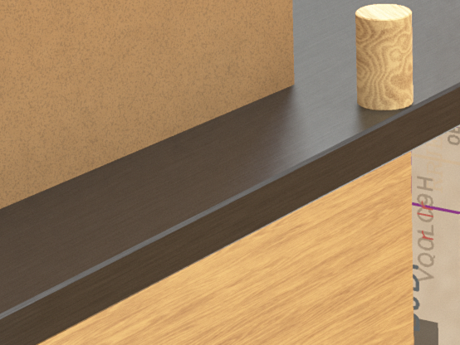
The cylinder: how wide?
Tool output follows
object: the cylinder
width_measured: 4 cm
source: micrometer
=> 4 cm.
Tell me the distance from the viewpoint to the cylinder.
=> 300 cm.
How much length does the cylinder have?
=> 8 cm.
